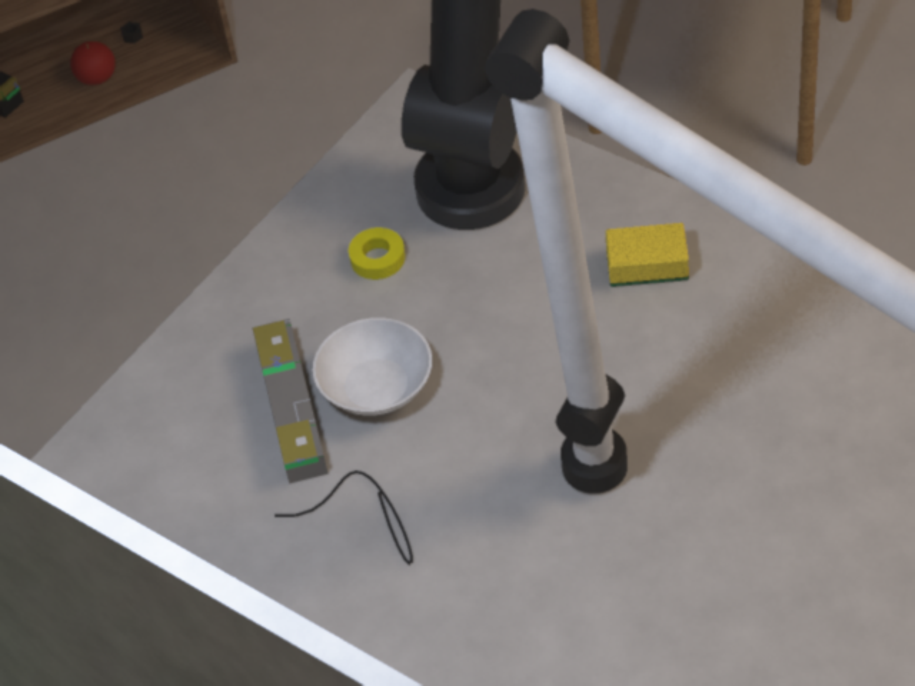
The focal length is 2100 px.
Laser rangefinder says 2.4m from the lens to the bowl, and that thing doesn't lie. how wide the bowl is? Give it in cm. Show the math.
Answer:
Distance = 240.0 cm (from the question)
Edge pixels: (334, 403), (411, 326)
Size in the image = sqrt((411 - 334)**2 + (403 - 326)**2) = 109 px
Real size = distance * size in the image / focal length = 240.0 * 109 / 2100 = 12.5 cm
